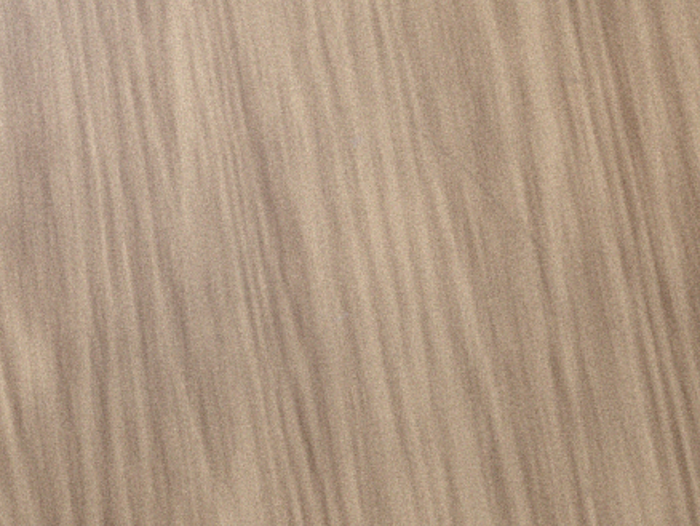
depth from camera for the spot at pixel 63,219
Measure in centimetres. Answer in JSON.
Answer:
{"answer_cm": 13.6}
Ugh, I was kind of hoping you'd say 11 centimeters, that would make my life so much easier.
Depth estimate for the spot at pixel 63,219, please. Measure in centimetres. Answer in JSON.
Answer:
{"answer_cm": 13.6}
